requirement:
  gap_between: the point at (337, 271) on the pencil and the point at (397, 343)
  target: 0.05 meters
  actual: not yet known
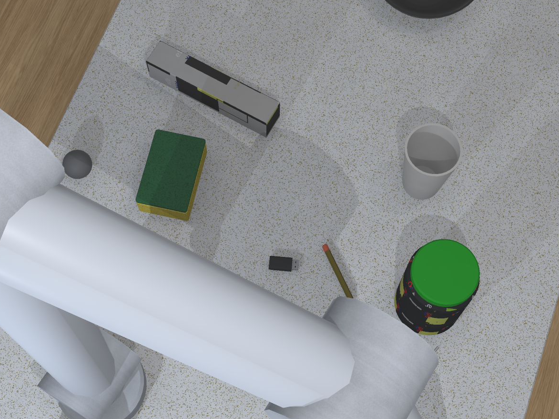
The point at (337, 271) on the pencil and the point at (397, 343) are 0.65 meters apart.
